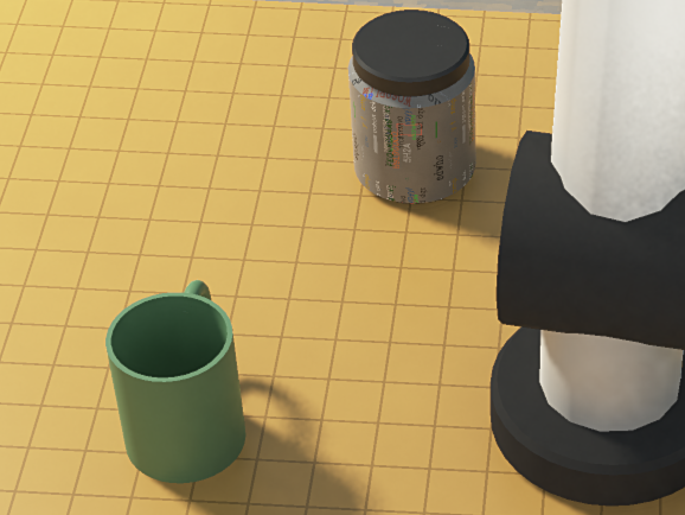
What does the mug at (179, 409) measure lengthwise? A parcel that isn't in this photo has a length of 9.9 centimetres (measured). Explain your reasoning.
Depth ≈ 116.8 cm
Edges: (160, 293), (196, 480)
Span in pixels = sqrt((196 - 160)^2 + (480 - 293)^2) = 190 px
Focal length ≈ 2040 px
Actual span = depth * span in pixels / focal length = 116.8 * 190 / 2040 = 10.9 cm
